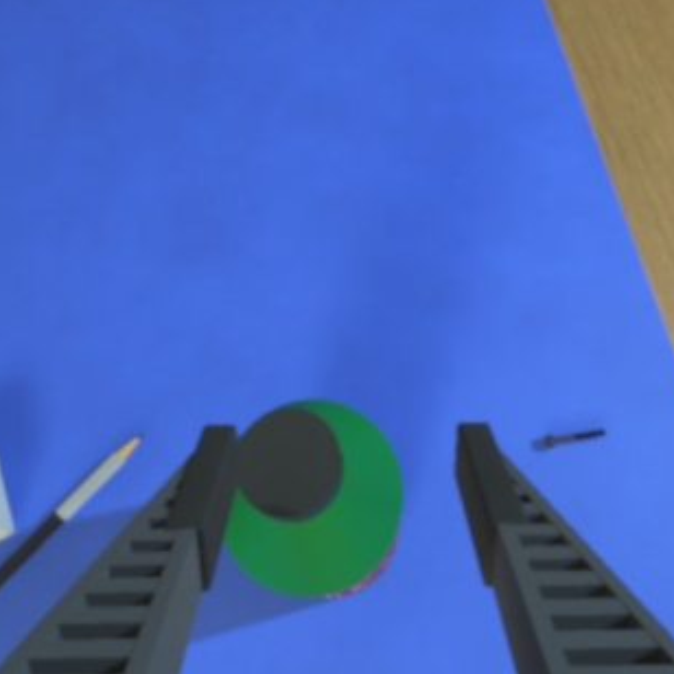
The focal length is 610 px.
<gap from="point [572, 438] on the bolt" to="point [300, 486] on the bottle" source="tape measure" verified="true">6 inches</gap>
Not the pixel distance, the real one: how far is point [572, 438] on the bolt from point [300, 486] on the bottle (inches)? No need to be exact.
6

